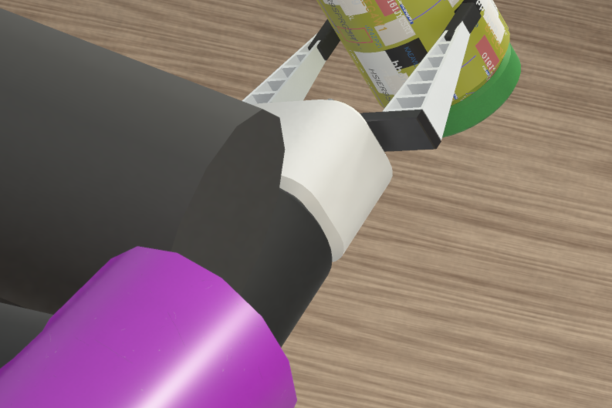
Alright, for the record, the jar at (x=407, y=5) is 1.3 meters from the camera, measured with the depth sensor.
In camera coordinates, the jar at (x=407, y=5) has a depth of 1.3 meters.
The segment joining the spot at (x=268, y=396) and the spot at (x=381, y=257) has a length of 1.523 meters.
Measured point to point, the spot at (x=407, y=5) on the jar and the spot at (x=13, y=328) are 0.424 meters apart.
